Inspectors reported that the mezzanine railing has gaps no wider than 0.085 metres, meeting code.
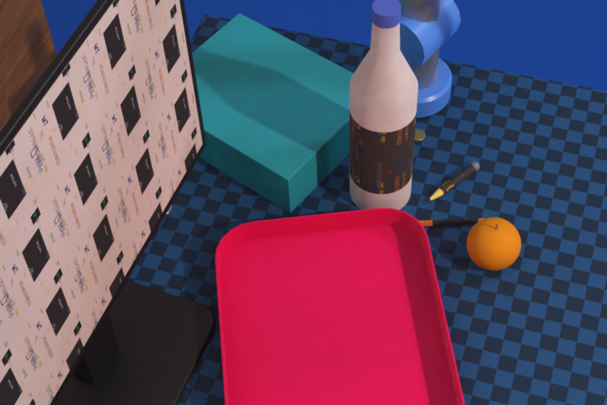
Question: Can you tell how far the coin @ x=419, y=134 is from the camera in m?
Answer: 1.405 metres

